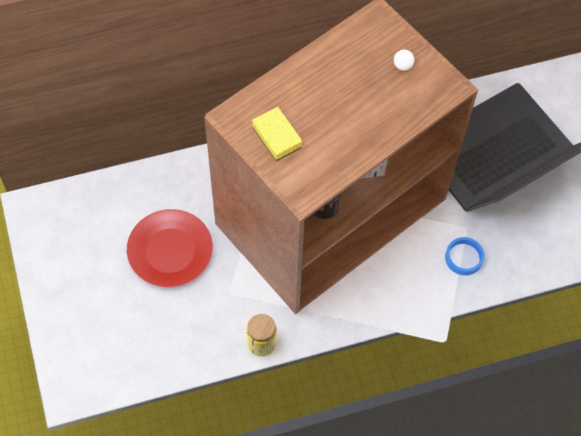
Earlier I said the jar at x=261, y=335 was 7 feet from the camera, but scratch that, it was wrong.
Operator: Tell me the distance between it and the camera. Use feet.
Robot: 8 feet
